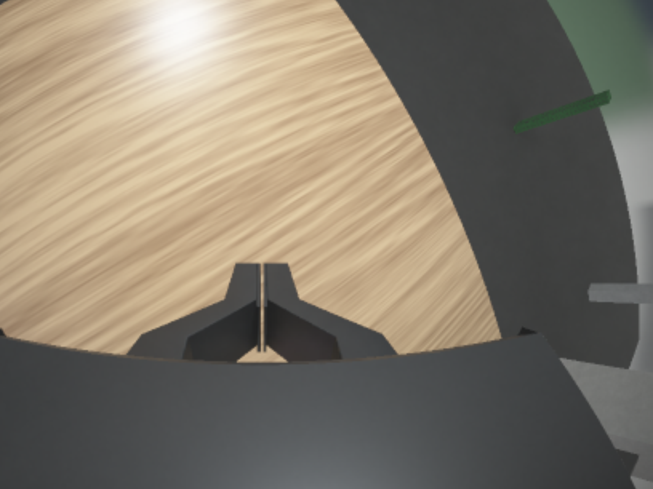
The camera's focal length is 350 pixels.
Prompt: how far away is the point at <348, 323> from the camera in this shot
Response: 3.2 inches

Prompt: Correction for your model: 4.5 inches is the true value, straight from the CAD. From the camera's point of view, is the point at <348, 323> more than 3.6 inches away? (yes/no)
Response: yes

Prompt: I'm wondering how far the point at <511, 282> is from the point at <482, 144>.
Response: 42.1 inches

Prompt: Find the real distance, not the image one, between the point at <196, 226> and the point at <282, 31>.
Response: 11.8 inches

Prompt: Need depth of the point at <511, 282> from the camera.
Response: 98.4 inches

